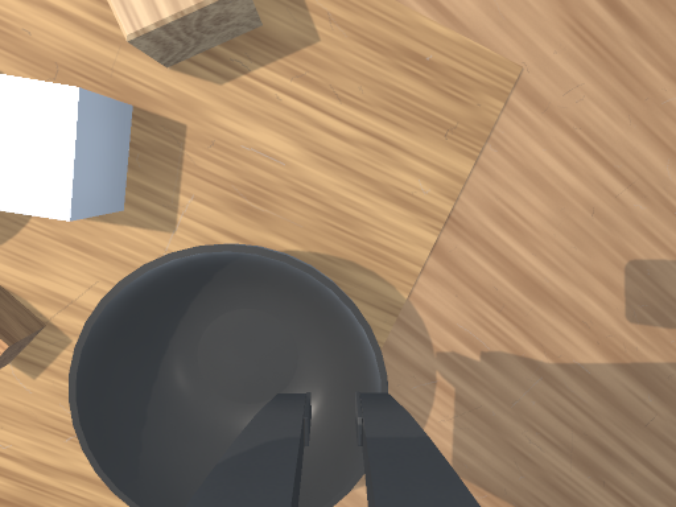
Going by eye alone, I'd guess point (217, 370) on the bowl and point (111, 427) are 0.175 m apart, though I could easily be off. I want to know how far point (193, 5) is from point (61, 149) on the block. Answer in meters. 0.073 m
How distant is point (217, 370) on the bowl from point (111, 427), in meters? 0.053 m
